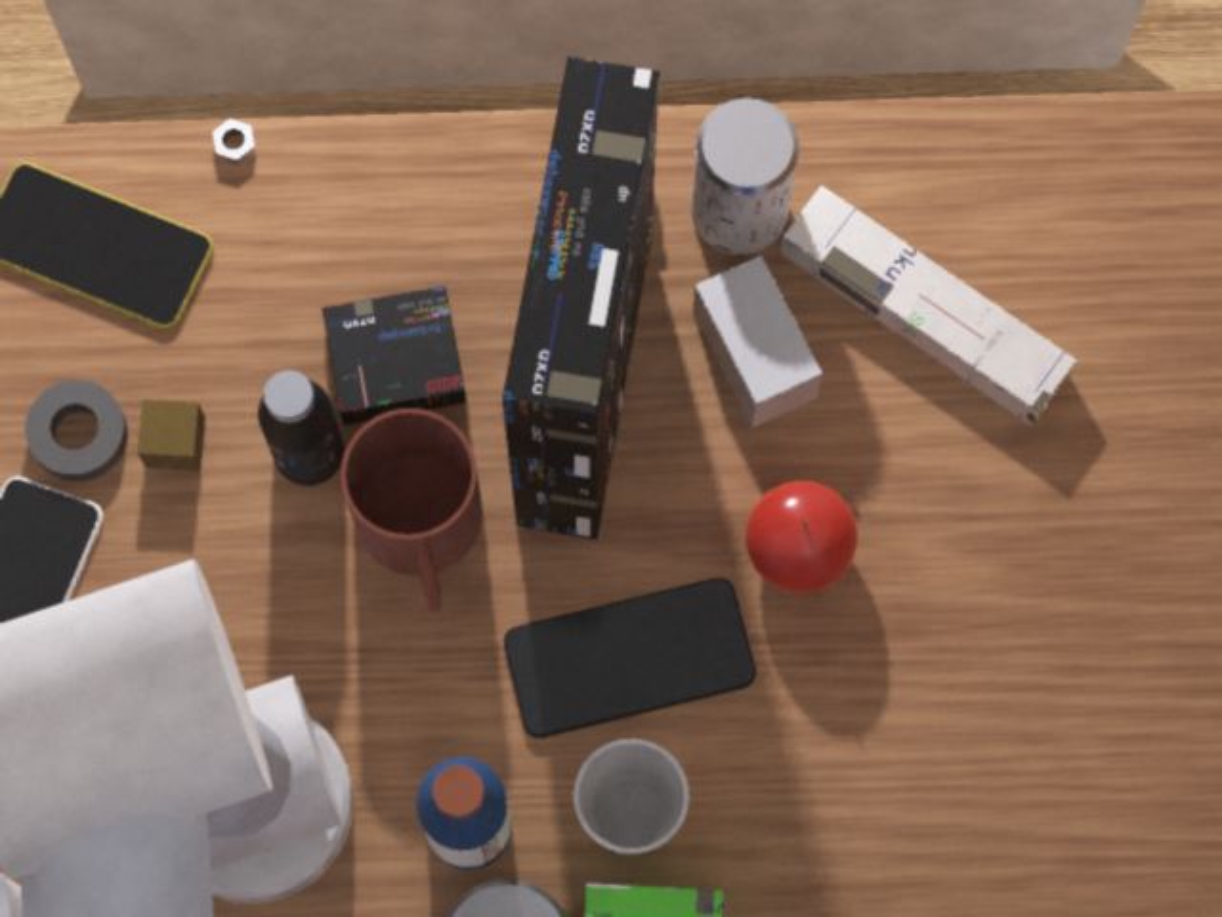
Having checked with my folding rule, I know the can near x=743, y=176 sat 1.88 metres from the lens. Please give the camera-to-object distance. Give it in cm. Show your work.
Depth ≈ 188.0 cm (from the question)
Answer: 188.0 cm
